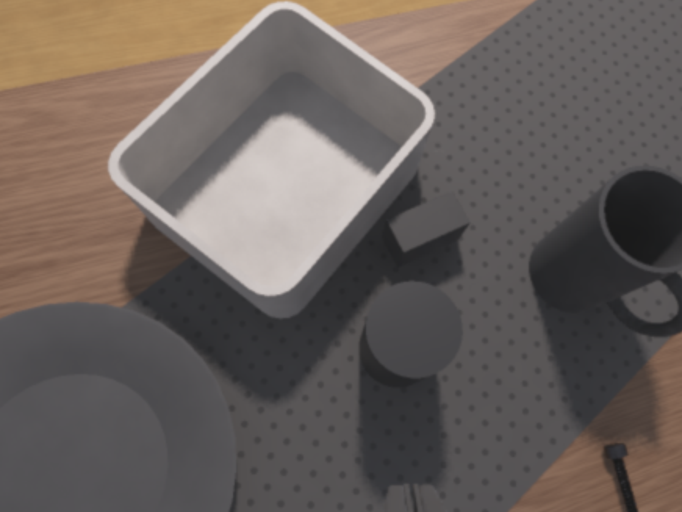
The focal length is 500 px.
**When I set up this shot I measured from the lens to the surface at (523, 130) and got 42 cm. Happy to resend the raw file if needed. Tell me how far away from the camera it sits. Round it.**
42 cm

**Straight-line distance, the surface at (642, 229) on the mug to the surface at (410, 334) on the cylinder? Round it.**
approx. 19 cm

